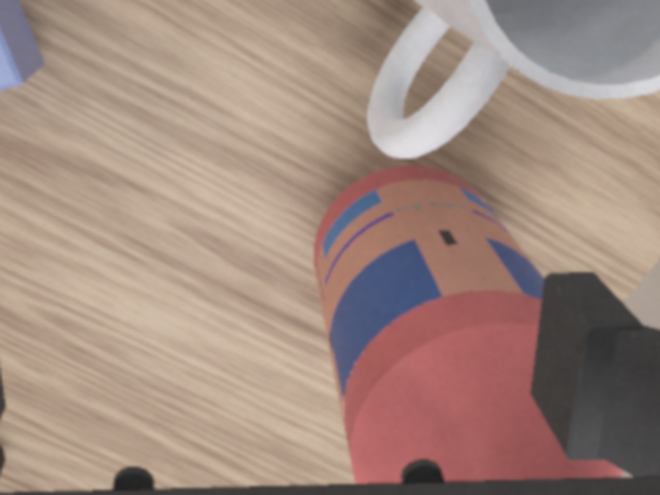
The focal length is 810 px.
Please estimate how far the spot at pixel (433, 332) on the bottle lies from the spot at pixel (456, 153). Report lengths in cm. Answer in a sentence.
It comes to 11.3 cm.

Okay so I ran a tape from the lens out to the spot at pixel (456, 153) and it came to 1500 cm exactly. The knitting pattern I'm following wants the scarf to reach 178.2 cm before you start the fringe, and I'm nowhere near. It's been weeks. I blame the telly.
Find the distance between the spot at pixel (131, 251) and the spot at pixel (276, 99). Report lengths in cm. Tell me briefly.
Roughly 7.7 cm in a straight line.

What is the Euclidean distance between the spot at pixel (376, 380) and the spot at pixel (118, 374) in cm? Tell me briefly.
approx 15.2 cm

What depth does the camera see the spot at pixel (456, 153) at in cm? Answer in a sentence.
1500 cm can't be right. It looks like about 28.7 cm.

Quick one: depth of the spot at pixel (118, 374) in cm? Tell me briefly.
31.1 cm from the camera.

